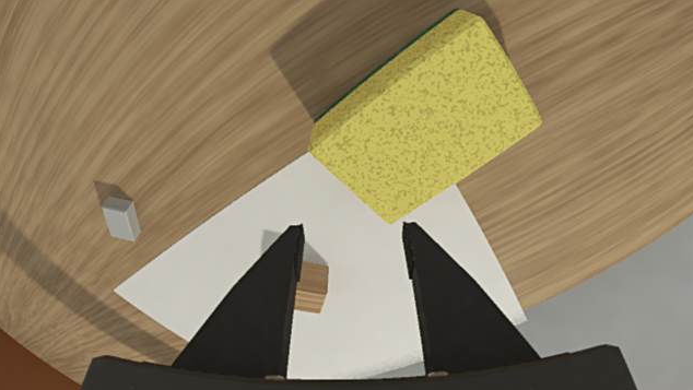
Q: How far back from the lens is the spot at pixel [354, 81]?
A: about 175 millimeters
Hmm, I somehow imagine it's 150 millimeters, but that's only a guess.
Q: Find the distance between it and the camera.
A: about 175 millimeters
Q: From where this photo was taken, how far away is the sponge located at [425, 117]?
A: about 150 millimeters
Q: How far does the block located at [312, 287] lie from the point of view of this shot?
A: about 238 millimeters
